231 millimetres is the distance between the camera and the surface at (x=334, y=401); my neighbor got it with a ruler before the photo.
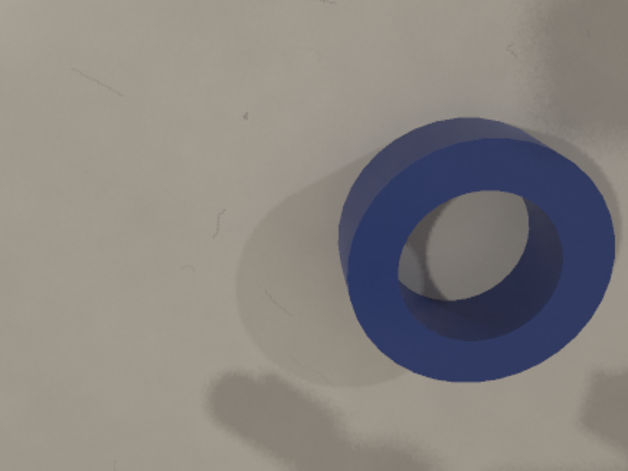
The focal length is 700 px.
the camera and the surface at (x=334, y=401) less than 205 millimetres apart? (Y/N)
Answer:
N.
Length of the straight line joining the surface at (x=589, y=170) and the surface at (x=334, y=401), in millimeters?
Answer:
105
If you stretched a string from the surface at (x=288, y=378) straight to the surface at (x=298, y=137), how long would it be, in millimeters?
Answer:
79
